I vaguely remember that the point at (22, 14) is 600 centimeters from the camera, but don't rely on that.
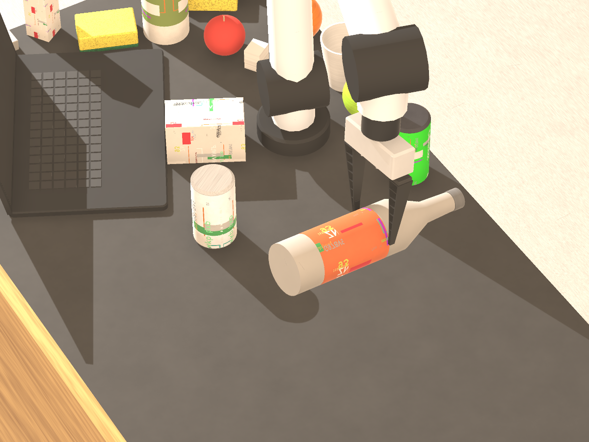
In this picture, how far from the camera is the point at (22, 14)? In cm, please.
535
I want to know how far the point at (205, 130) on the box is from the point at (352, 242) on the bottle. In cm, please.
52
